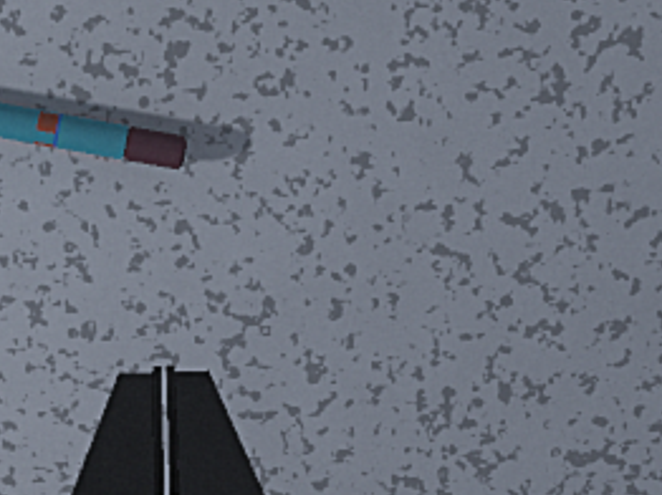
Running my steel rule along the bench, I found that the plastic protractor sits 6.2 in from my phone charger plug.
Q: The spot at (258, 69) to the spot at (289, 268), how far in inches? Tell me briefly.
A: 2.1 in
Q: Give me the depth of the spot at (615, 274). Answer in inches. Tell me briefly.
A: The camera is 10.6 in from the spot at (615, 274).
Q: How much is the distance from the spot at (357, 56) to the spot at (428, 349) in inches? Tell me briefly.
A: My estimate is 3.3 in.
